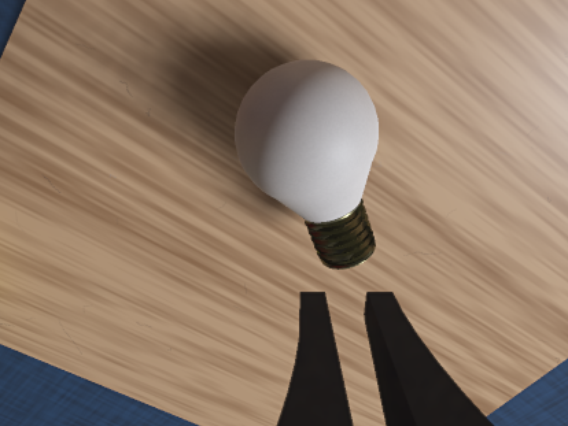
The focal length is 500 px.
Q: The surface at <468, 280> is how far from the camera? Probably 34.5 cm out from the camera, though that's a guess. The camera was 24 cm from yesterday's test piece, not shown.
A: about 26.6 cm
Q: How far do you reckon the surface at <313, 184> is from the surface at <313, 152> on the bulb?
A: about 1.2 cm
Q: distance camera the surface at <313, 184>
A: about 17.2 cm
